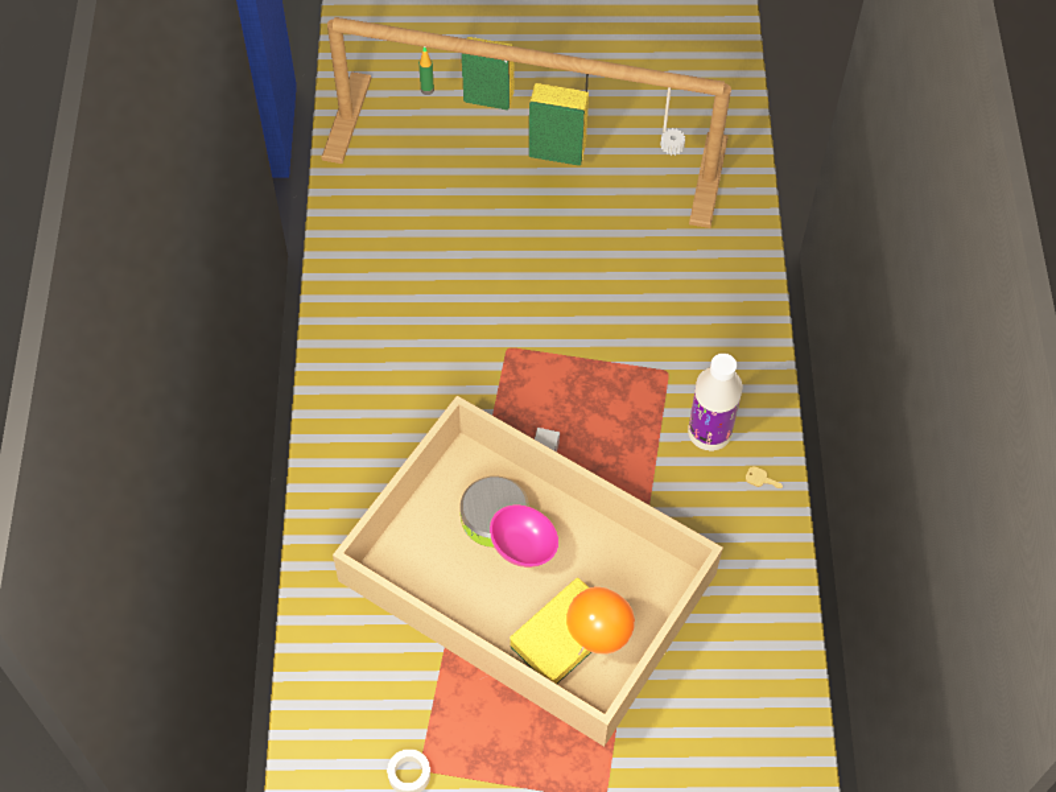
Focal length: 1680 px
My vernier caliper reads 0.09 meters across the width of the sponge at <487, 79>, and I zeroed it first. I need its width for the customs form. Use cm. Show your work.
Actual size = 9.0 cm (your figure)
There's nothing to calculate: the width is 9.0 cm.
